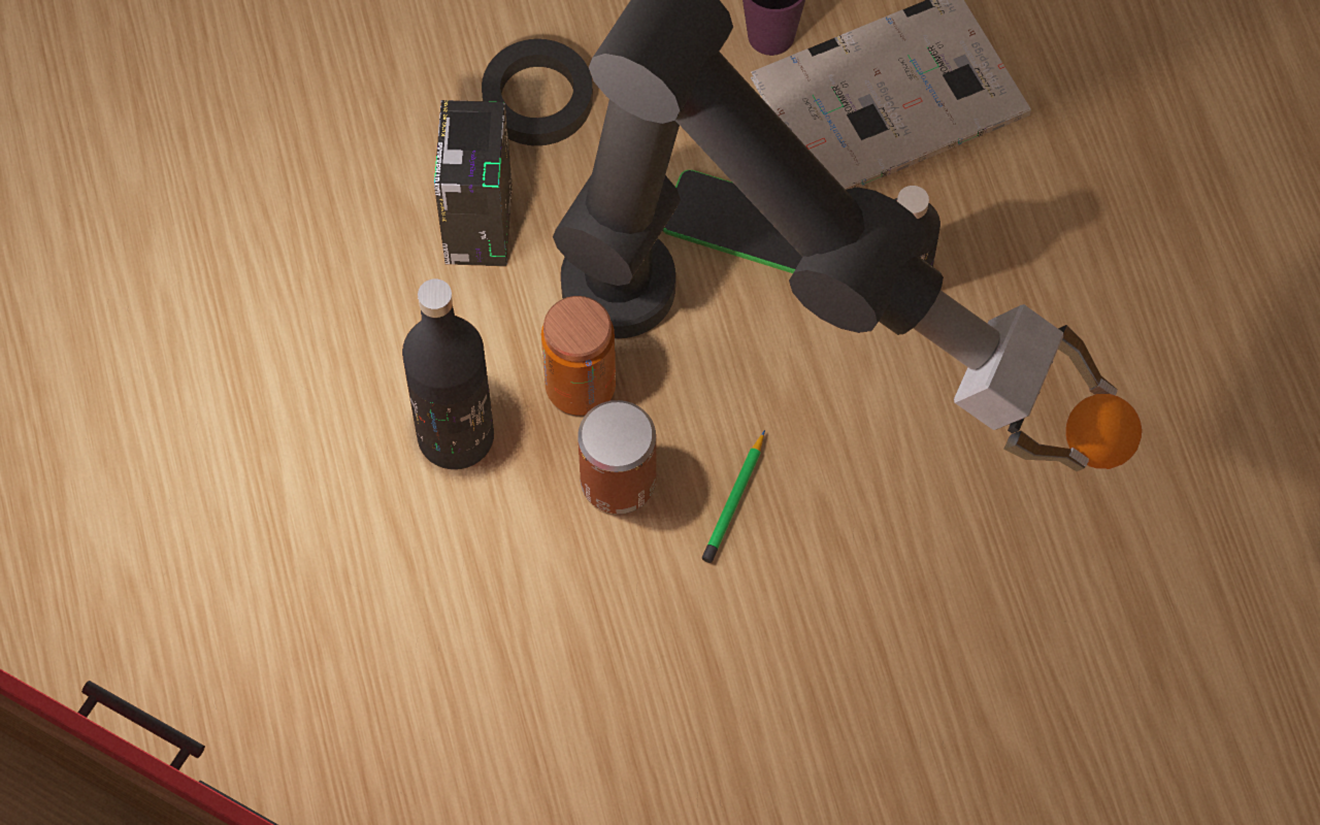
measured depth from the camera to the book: 3.01 m
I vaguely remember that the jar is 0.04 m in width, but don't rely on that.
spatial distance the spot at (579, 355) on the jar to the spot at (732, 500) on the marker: 0.21 m
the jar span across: 0.07 m
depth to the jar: 2.75 m
